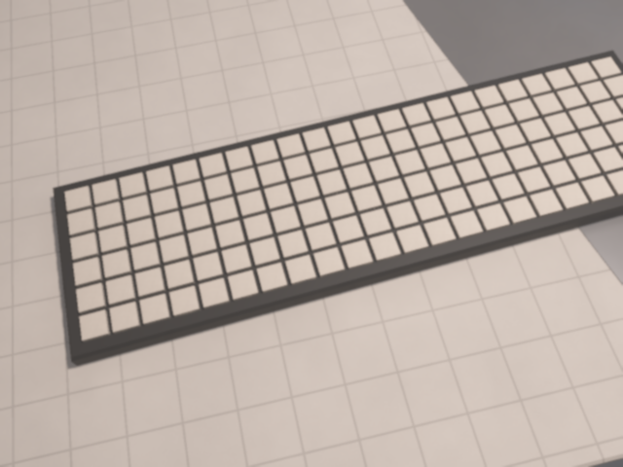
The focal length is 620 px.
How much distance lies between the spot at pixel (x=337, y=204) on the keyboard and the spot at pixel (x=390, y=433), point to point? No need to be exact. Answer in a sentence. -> Taking depth into account, the spot at pixel (x=337, y=204) on the keyboard and the spot at pixel (x=390, y=433) are 15 centimeters apart.
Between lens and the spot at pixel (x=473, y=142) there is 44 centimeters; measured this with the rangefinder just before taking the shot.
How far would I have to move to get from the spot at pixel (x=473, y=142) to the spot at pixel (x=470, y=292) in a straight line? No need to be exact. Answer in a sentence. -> The vector from the spot at pixel (x=473, y=142) to the spot at pixel (x=470, y=292) has a length of 11 centimeters.
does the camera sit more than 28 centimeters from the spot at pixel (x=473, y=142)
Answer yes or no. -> Yes.
